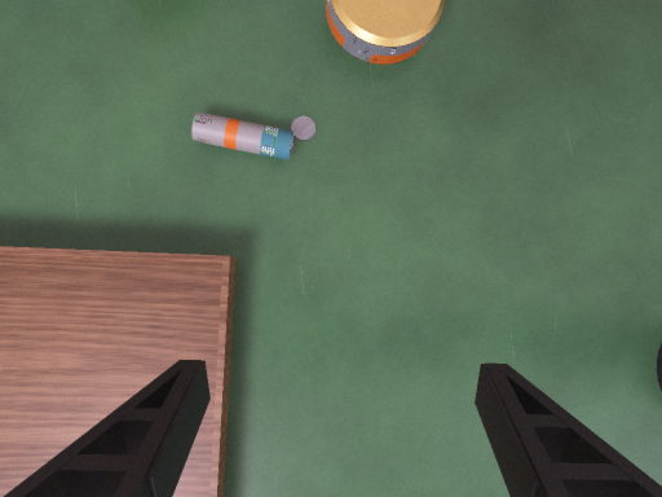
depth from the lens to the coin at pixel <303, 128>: 33.6 cm
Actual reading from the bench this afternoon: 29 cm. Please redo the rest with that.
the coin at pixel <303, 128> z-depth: 29 cm
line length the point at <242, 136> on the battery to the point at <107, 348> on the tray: 15.1 cm
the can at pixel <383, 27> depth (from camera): 27 cm
